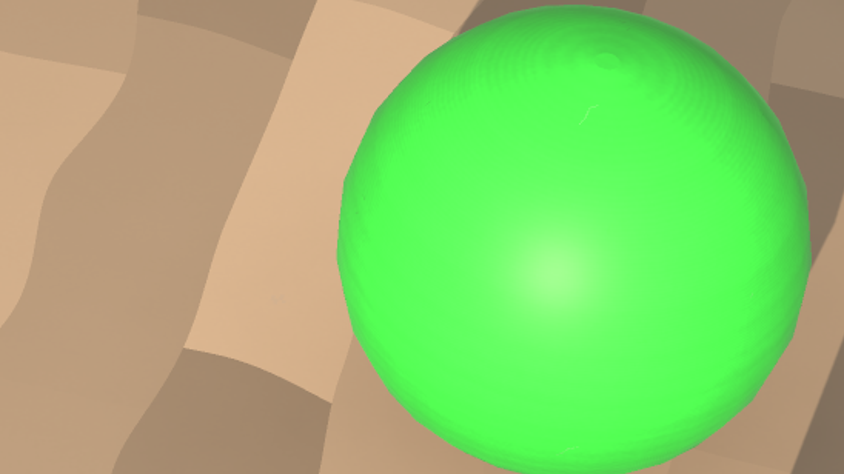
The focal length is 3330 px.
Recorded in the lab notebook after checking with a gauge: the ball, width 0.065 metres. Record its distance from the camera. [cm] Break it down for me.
True span: about 6.5 cm (from the question)
Edge pixels: (344, 185), (801, 299)
Span in the image = sqrt((801 - 344)^2 + (299 - 185)^2) = 471 px
Distance from the camera = focal length * true span / span in the image = 3330 * 6.5 / 471 = 46.0 cm
